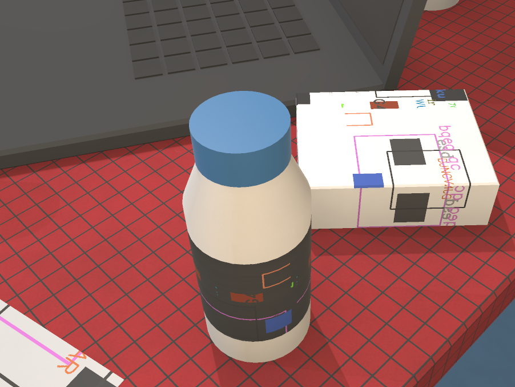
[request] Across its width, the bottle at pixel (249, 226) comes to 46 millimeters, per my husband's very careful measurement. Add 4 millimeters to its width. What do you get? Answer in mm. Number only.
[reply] 50
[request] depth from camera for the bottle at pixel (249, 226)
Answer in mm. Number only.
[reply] 212
